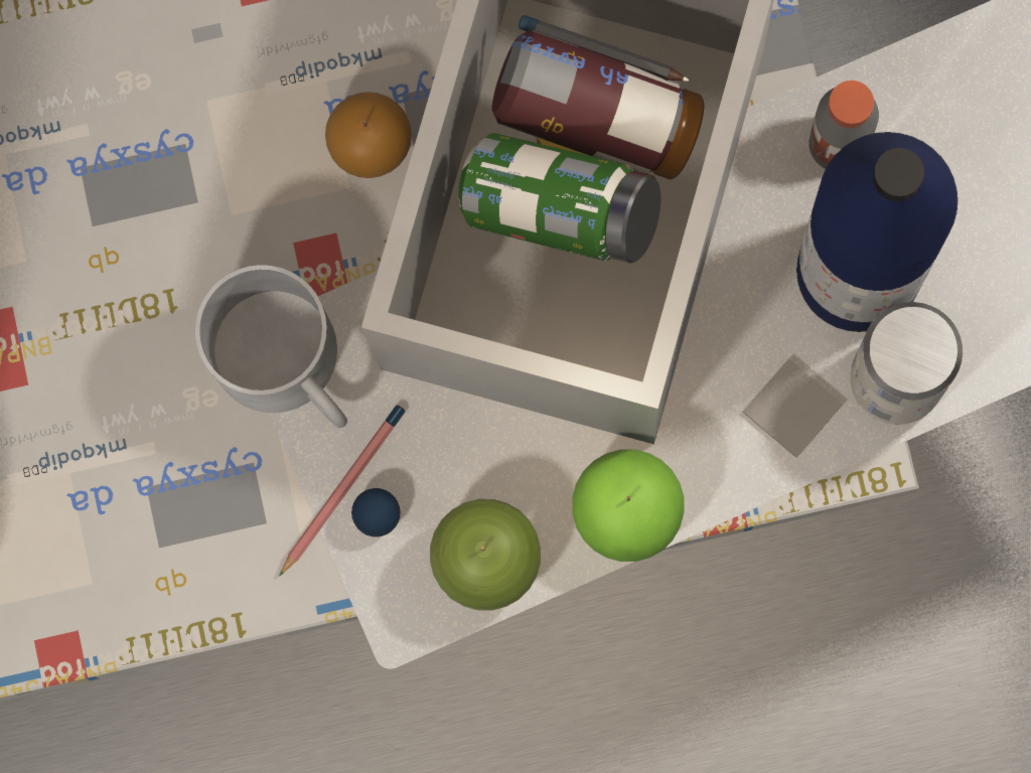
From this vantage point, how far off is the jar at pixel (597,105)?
around 2.05 meters
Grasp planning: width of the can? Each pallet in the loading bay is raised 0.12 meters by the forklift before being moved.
around 0.06 meters
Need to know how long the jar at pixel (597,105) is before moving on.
around 0.14 meters
